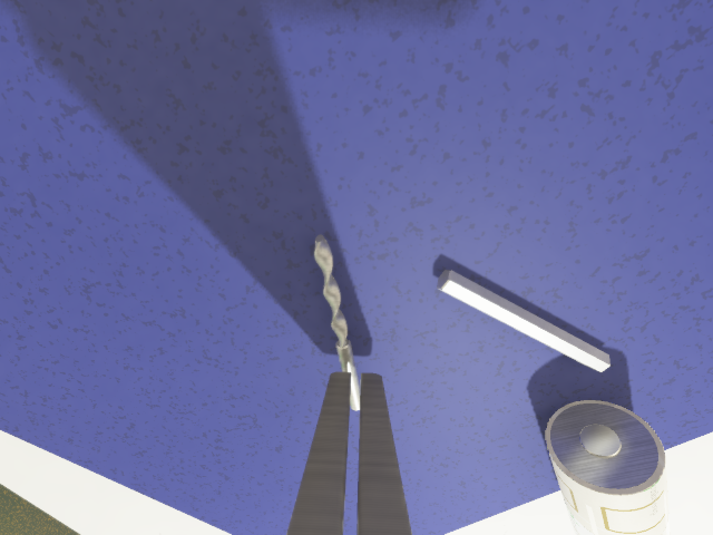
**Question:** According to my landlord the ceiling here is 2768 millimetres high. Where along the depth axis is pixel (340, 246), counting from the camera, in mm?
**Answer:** 102 millimetres

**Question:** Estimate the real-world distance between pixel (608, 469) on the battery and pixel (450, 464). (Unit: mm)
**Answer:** 63 millimetres

